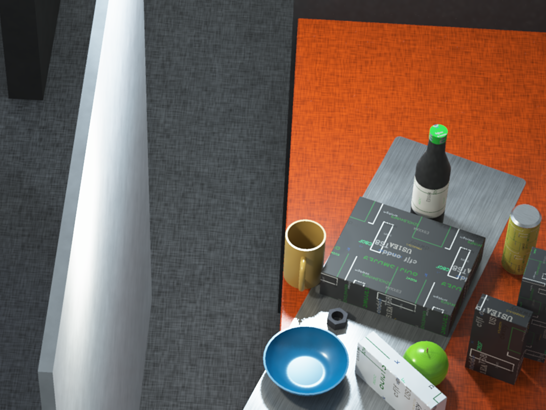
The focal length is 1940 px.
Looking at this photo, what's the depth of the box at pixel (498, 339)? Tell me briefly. Depth: 3.12 meters.
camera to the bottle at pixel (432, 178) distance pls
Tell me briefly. Approximately 3.3 meters.
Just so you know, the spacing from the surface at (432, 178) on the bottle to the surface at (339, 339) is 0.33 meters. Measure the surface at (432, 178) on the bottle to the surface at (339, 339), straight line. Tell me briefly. Using the given value, 0.33 meters.
